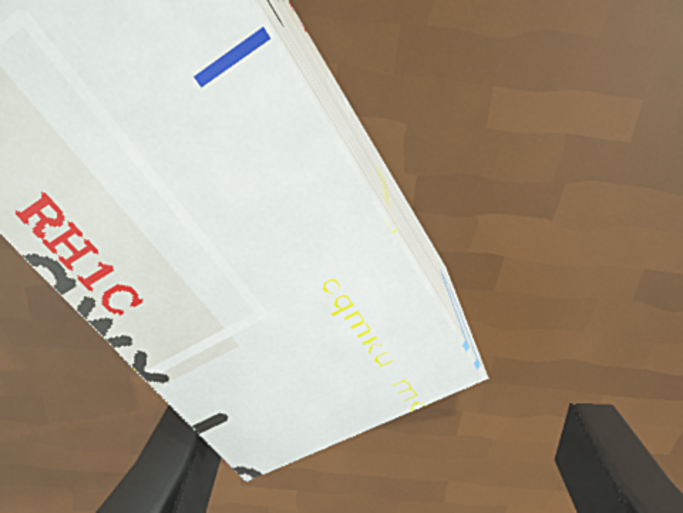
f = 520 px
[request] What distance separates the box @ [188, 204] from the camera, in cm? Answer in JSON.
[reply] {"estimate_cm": 7.5}
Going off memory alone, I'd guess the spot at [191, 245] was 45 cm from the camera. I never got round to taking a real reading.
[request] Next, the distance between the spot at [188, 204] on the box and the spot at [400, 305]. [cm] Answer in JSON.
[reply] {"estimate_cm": 3.7}
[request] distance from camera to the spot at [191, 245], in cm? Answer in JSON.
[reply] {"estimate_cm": 7.8}
